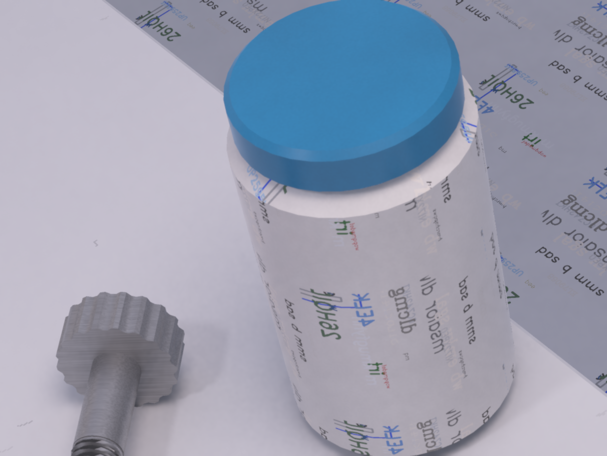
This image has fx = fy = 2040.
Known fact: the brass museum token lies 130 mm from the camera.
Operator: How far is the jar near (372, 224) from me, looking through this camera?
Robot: 536 mm, roughly.
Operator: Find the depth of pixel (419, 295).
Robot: Somewhere near 559 mm.
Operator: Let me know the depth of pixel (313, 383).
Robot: Roughly 596 mm from the viewpoint.
